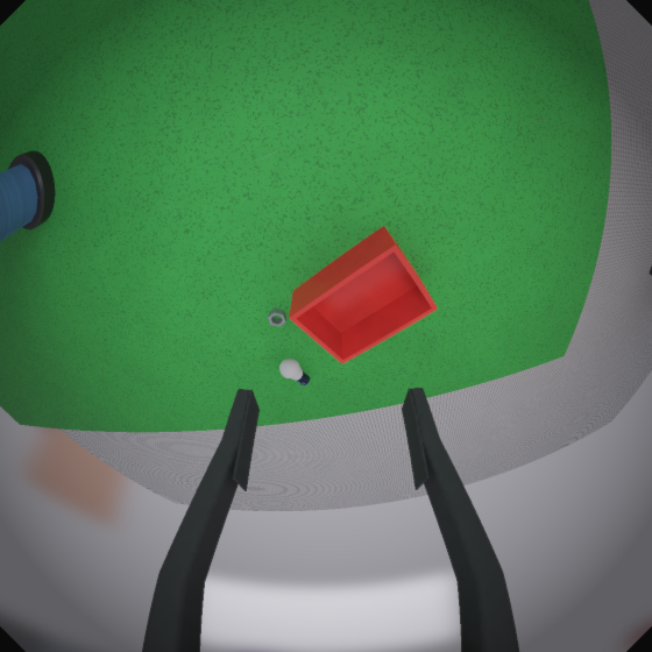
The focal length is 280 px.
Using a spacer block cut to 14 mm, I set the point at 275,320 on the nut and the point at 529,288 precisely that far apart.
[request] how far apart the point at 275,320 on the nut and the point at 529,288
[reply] Roughly 289 mm. The 14 mm figure must have the wrong number or unit.
